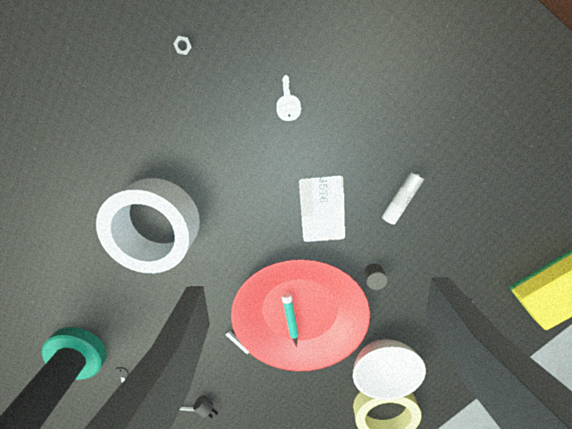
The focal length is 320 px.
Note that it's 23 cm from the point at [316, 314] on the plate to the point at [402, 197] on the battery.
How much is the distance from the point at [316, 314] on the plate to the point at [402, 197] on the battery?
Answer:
23 cm
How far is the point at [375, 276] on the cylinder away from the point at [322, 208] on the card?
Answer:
12.6 cm
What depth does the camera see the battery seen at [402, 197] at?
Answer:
42.6 cm
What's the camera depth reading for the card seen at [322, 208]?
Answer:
45.3 cm
